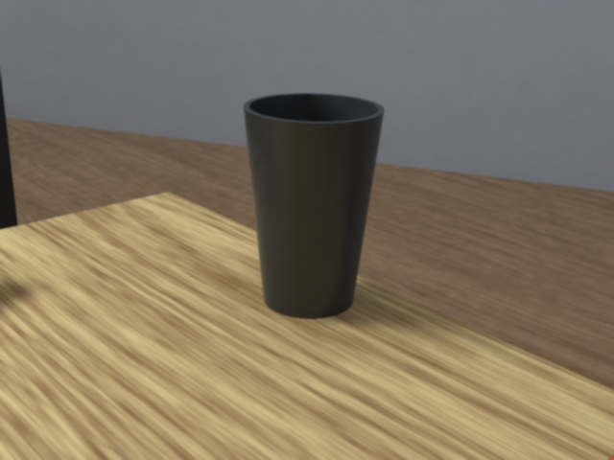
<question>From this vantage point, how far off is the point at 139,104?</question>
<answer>4.349 m.</answer>
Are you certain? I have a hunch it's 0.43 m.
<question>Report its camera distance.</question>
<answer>4.349 m.</answer>
